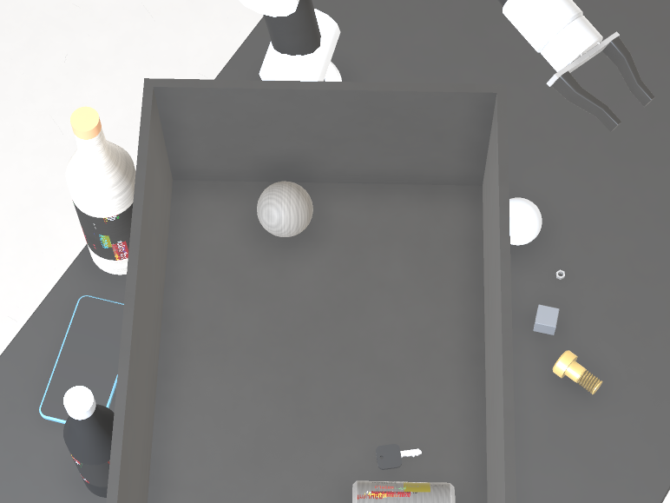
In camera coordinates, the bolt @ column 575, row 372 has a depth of 6.1 ft.
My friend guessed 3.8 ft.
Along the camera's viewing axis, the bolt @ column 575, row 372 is 6.1 ft out.
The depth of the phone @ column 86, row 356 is 6.2 ft.
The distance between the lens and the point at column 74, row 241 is 8.8 ft.
